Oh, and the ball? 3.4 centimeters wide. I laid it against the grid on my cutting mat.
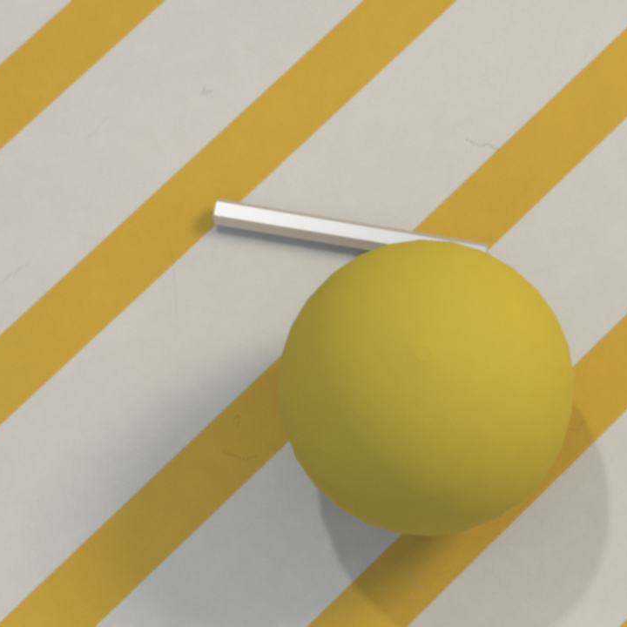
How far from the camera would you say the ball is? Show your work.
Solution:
True size ≈ 3.4 cm (given)
Edge pixels: (289, 440), (563, 334)
Size in the image = √((563 − 289)² + (440 − 334)²) = 294 px
Focal length ≈ 2450 px
Depth = focal length × true size / size in the image = 2450 × 3.4 / 294 = 28.3 cm
